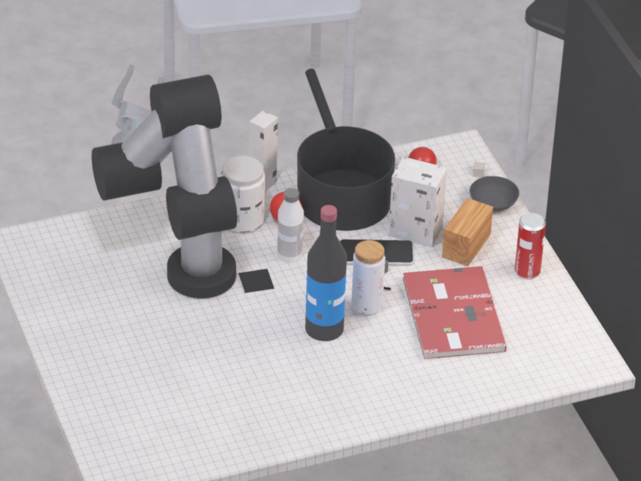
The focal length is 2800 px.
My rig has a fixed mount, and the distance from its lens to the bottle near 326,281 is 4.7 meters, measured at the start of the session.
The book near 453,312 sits 4.8 meters from the camera.
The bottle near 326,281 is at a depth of 4.7 meters.
